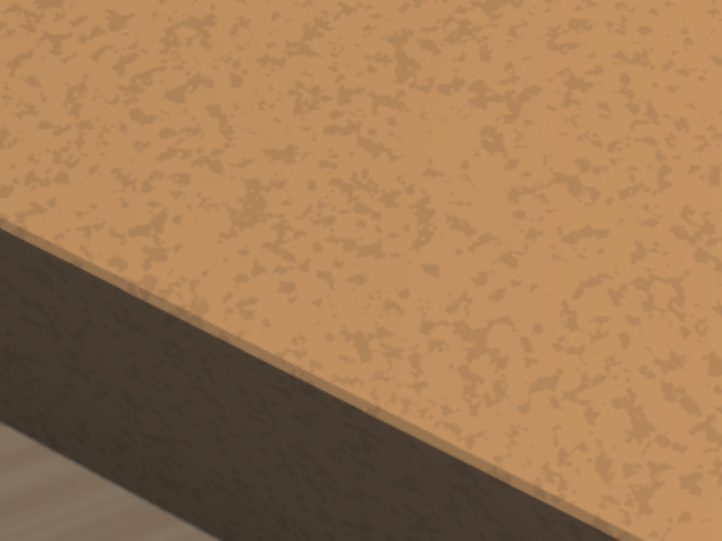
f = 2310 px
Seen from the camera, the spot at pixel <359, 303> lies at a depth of 0.25 metres.
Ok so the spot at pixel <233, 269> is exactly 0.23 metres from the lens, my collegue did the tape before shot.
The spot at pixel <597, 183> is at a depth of 0.23 metres.
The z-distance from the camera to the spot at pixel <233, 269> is 0.23 metres.
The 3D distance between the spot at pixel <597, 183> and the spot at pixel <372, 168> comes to 0.02 metres.
